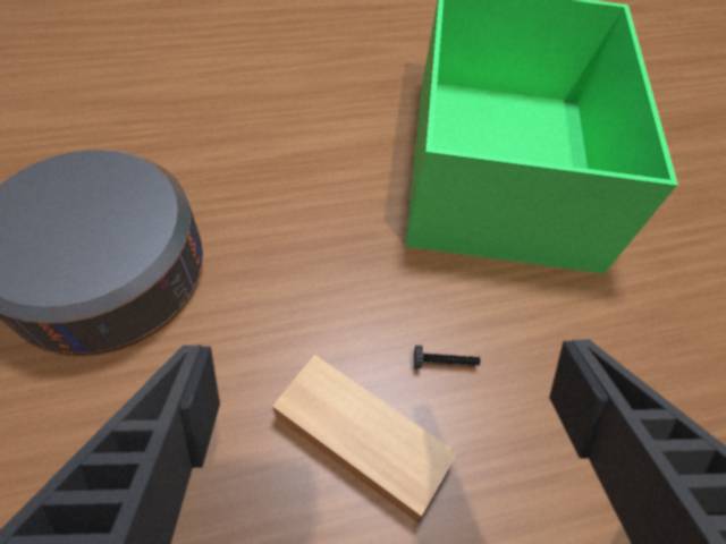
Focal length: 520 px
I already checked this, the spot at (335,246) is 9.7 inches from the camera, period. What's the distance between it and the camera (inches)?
The camera is 9.7 inches from the spot at (335,246).
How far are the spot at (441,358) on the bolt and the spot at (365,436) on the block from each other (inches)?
1.8 inches
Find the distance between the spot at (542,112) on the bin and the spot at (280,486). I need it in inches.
9.6 inches
